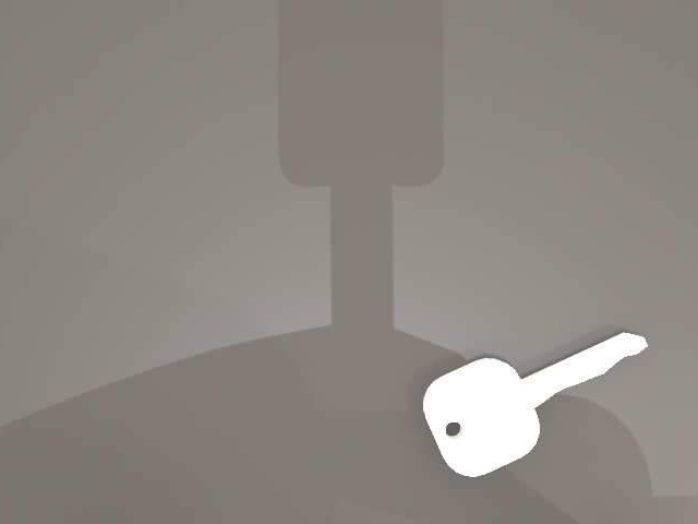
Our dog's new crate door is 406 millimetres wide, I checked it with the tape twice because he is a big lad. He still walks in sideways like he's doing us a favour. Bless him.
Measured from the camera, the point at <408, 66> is 138 millimetres away.
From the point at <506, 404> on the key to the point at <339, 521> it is 46 millimetres.
